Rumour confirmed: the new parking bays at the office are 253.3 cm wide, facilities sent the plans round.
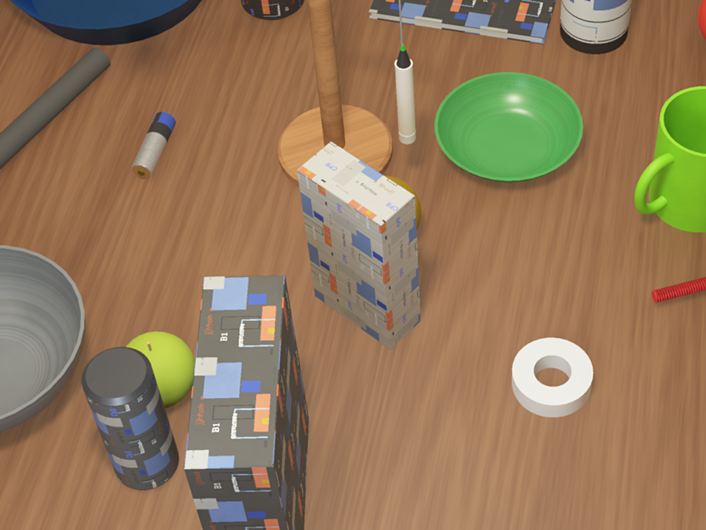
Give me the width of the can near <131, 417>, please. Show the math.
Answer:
Depth ≈ 111.1 cm
Edges: (98, 428), (164, 408)
Size in the image = √((164 − 98)² + (428 − 408)²) = 69 px
Focal length ≈ 1460 px
Real size = depth × size in the image ÷ focal length = 111.1 × 69 ÷ 1460 = 5.3 cm
